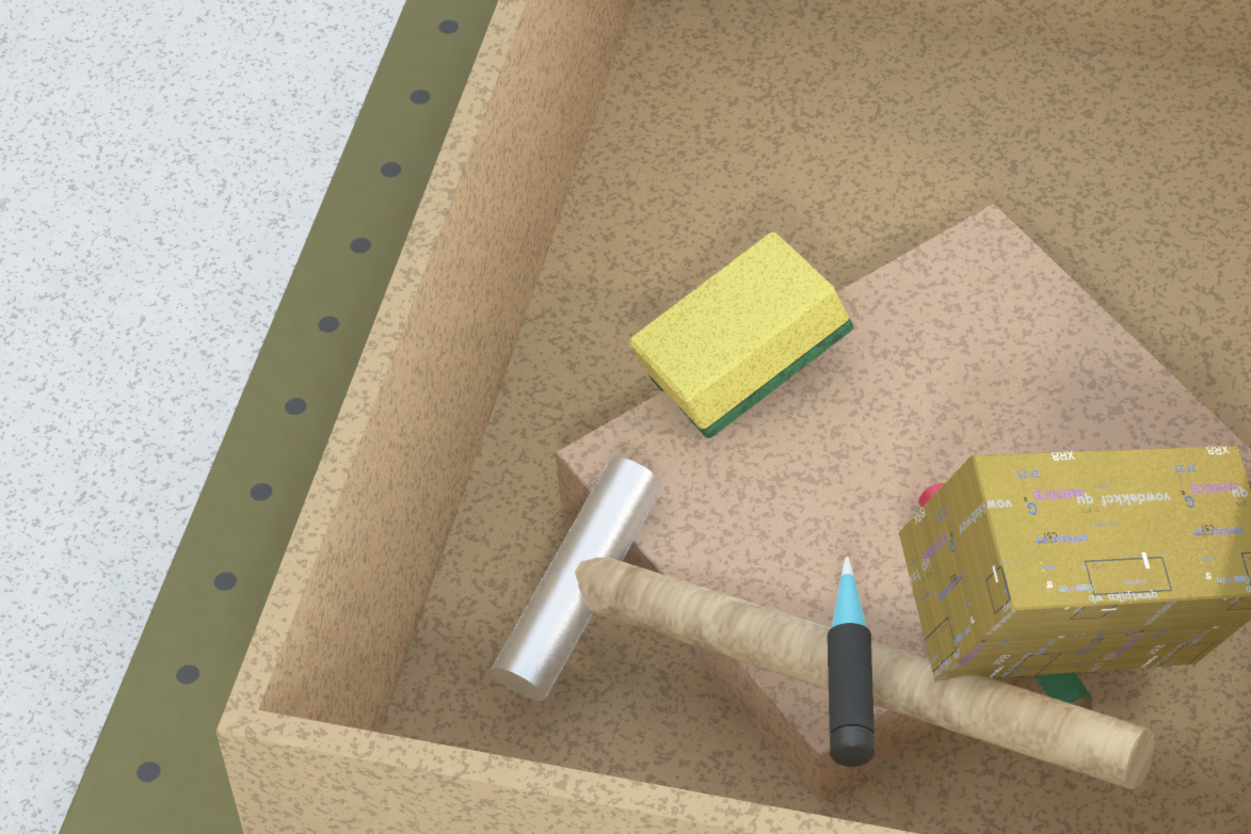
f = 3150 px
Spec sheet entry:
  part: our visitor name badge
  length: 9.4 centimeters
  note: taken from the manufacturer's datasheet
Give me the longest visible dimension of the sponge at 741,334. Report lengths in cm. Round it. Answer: 9 centimeters, roughly.
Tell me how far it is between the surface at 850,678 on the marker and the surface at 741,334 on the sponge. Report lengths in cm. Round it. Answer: Roughly 21 centimeters.
